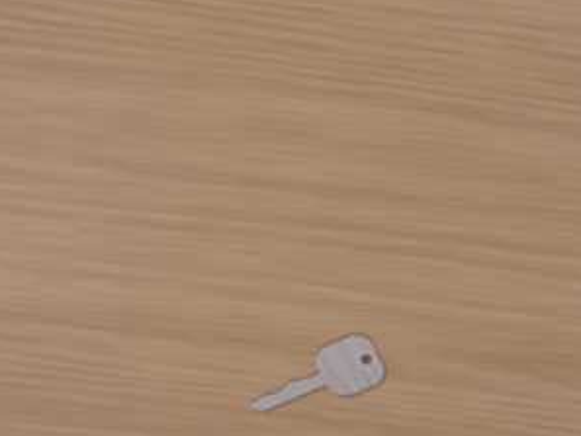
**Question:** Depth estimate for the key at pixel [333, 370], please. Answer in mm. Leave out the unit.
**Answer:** 243

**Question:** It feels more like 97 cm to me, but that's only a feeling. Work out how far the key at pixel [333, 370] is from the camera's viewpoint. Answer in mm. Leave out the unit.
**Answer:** 243

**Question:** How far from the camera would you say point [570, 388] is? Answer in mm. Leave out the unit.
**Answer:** 246

